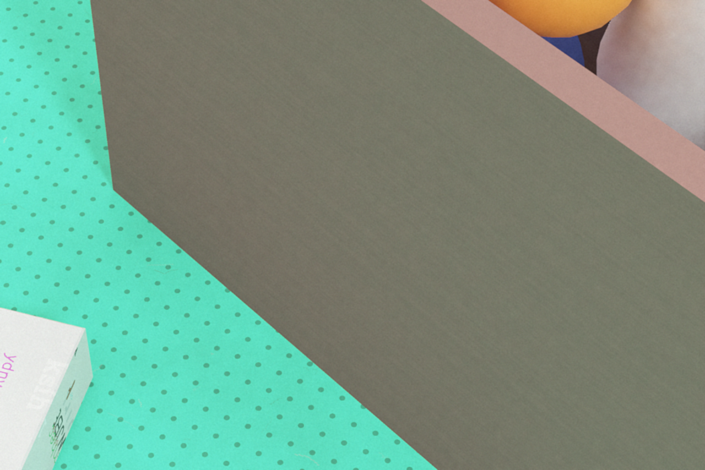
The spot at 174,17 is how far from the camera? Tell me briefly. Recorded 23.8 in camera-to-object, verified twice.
Depth: 23.8 in.
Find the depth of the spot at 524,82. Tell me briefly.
18.8 in.
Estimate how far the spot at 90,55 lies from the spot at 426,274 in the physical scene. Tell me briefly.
10.3 in
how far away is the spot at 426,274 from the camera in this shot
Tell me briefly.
The depth is 22.7 in.
